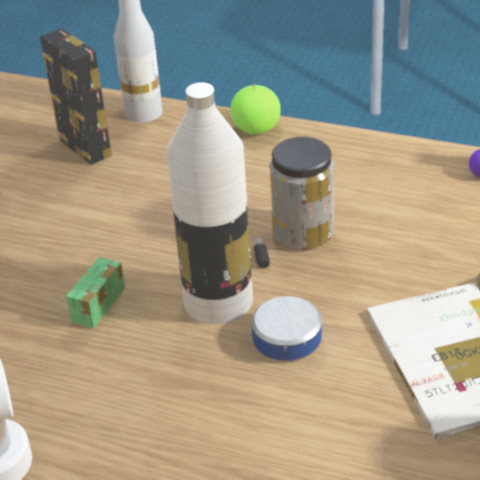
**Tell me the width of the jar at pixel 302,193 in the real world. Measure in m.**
0.08m

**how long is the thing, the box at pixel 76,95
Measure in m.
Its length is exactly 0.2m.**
0.2m

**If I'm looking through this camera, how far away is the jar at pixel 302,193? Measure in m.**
1.4m

